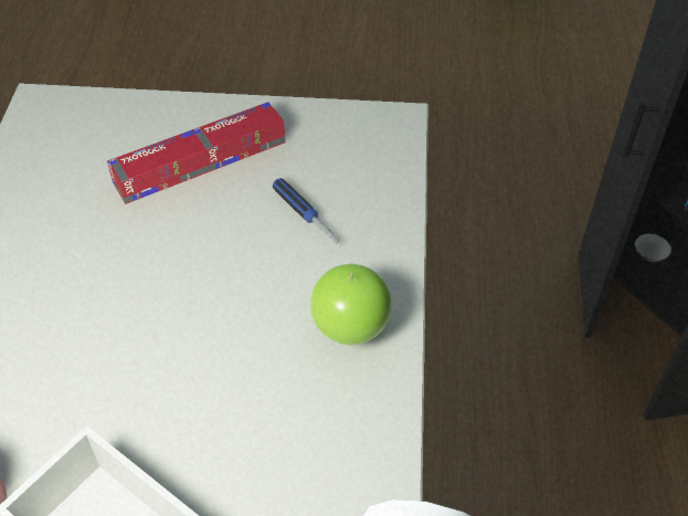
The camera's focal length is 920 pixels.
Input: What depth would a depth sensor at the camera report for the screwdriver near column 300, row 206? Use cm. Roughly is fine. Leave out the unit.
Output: 105
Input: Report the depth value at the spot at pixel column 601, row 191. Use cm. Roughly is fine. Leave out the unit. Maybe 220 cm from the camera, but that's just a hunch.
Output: 203
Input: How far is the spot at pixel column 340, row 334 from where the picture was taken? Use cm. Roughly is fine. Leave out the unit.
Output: 90
